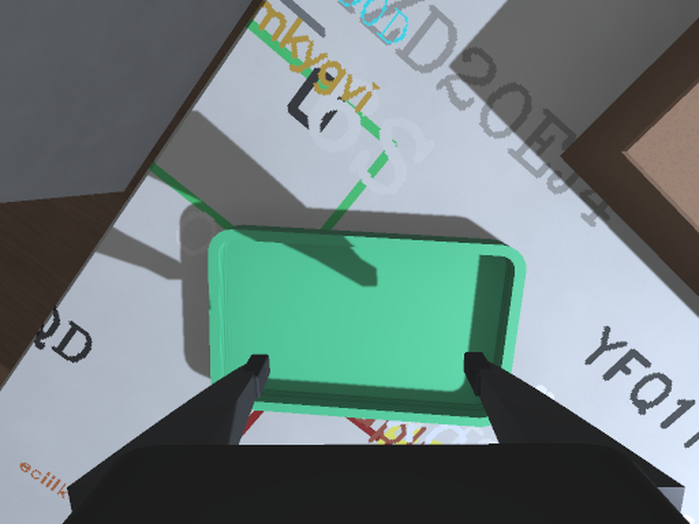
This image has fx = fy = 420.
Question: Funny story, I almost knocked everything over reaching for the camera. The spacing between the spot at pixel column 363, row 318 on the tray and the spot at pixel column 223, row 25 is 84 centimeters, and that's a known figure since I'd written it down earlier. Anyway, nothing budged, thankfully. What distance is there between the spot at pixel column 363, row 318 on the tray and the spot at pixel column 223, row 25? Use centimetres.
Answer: 84 centimeters.

